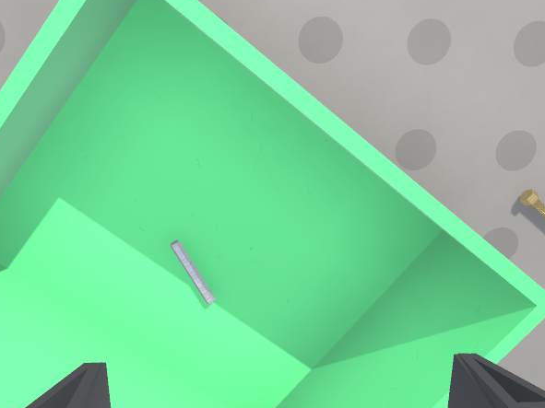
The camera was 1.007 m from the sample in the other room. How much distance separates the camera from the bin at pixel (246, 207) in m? 0.218 m.
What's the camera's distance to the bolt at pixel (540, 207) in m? 0.231 m.
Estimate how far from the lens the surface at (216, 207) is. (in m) 0.217 m.
